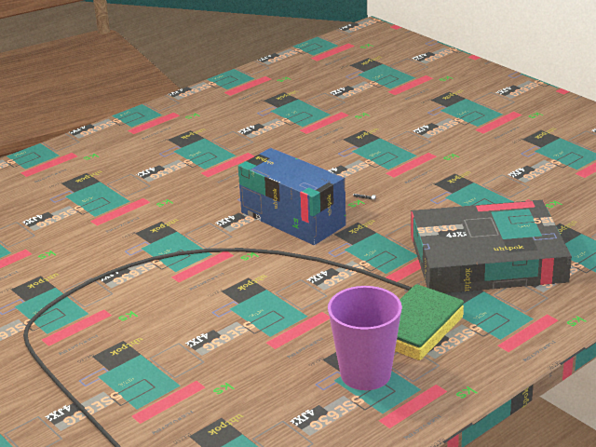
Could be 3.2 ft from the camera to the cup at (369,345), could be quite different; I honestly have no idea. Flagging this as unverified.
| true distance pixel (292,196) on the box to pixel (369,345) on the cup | 1.1 ft. |
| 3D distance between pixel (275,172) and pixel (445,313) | 1.1 ft. |
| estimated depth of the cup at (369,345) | 4.4 ft. |
